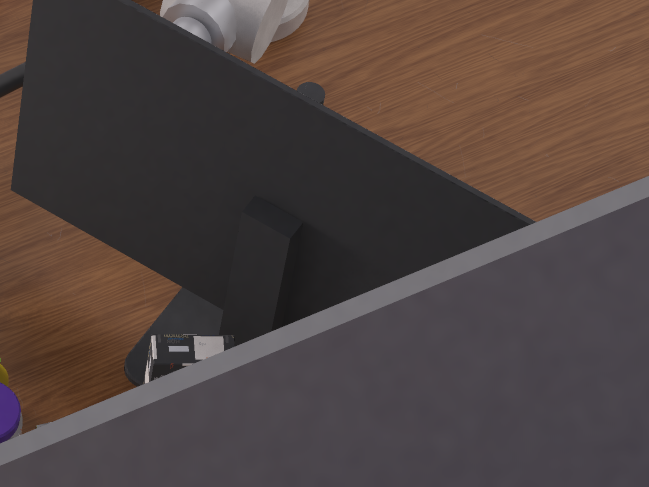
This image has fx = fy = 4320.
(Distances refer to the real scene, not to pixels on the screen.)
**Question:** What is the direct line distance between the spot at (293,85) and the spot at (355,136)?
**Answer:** around 0.61 metres

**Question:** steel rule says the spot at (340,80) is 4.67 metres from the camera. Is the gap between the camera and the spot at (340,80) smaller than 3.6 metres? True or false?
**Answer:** false

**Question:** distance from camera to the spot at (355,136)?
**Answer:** around 4.06 metres

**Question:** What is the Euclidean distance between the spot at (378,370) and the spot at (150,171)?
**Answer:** around 0.47 metres

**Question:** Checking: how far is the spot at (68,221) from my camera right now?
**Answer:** around 4.4 metres

